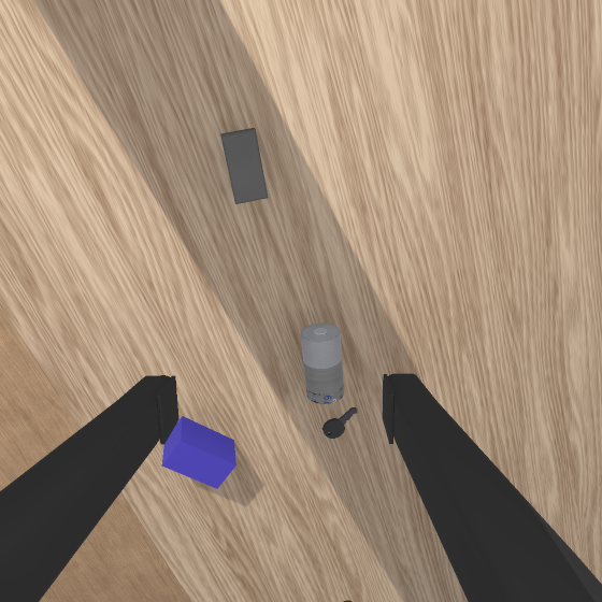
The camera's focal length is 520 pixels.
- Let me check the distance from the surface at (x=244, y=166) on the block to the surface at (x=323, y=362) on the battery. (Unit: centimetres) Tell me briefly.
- Estimated: 16.7cm.
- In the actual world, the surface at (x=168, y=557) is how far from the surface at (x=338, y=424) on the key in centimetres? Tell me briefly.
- roughly 22.4cm
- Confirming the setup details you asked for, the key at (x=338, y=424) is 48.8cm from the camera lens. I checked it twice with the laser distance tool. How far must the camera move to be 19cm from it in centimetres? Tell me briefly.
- That would be 29.8cm.
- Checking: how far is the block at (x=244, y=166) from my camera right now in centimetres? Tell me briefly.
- 37cm.
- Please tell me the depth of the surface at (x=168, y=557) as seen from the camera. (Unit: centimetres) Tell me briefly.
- 52.4cm from the camera.
